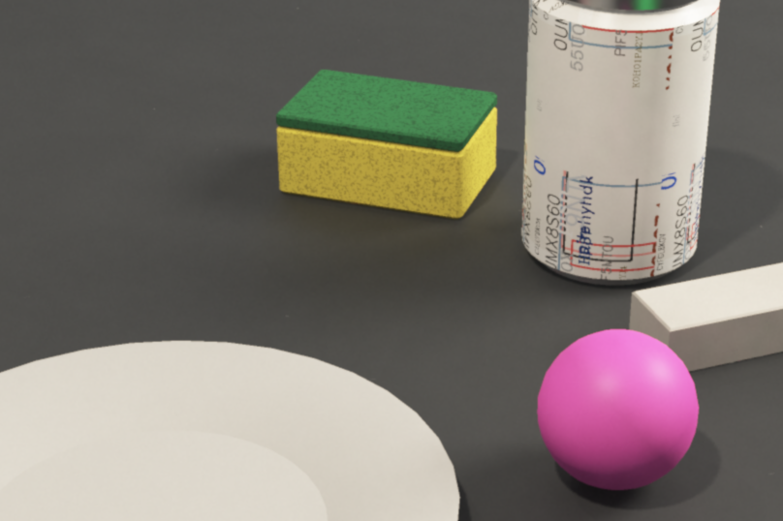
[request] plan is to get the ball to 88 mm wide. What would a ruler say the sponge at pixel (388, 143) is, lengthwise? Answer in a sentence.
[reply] I'd say 103 mm.
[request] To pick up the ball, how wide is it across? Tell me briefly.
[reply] Just about 55 mm.
